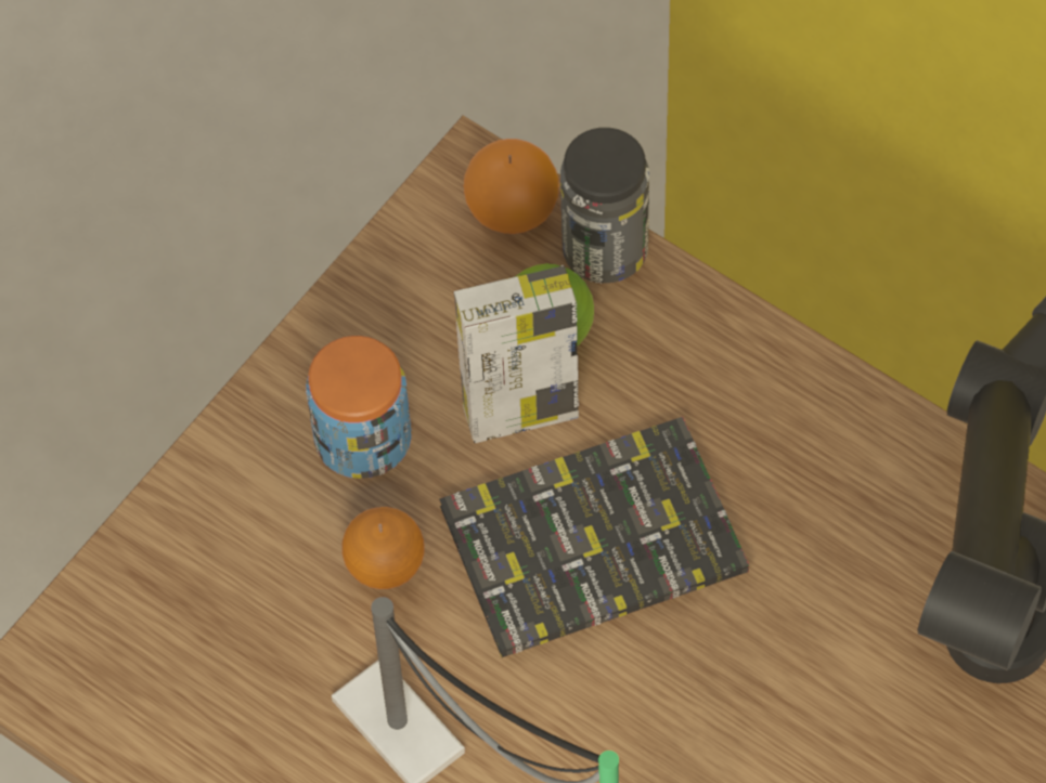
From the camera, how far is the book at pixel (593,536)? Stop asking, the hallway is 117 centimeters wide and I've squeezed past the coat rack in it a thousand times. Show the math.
True size ≈ 21.7 cm
Edge pixels: (469, 578), (716, 492)
Apparent size = sqrt((716 - 469)^2 + (578 - 492)^2) = 262 px
Focal length ≈ 3550 px
Depth = focal length * true size / apparent size = 3550 * 21.7 / 262 = 294.0 cm
